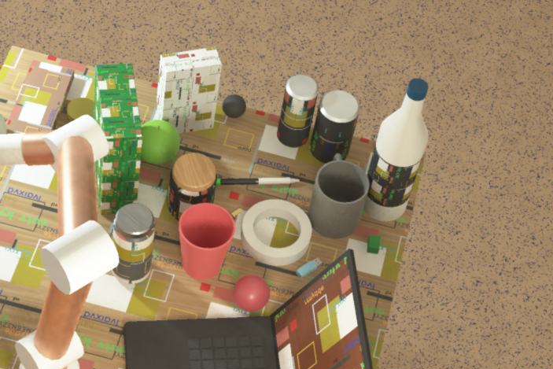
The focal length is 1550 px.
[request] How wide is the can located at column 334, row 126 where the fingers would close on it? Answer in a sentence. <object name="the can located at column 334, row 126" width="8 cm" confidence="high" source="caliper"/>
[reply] Edge to edge, the can located at column 334, row 126 spans 8 cm.
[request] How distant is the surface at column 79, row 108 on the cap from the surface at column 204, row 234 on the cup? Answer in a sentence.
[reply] Between the surface at column 204, row 234 on the cup and the surface at column 79, row 108 on the cap, the distance is 40 cm.
